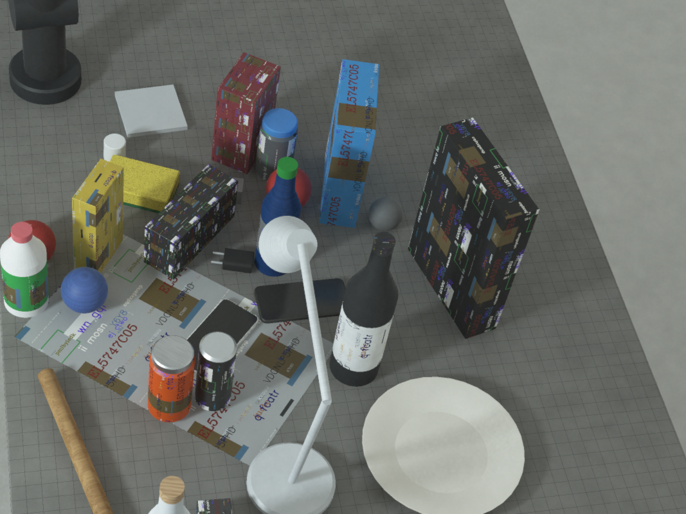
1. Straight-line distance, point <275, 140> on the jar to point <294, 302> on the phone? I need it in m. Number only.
0.28
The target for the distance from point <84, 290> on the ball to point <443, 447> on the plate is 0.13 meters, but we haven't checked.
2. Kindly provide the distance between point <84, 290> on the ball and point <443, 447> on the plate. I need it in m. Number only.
0.58
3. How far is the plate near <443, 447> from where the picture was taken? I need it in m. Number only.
2.04
